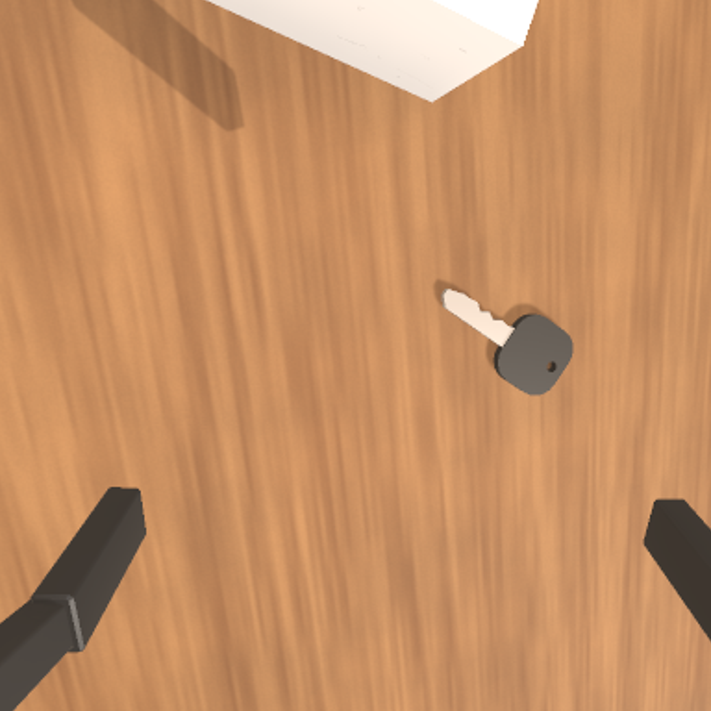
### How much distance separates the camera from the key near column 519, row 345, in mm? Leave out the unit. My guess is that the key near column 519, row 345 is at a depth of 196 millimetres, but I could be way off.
189

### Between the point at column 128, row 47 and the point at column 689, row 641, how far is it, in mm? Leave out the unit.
316

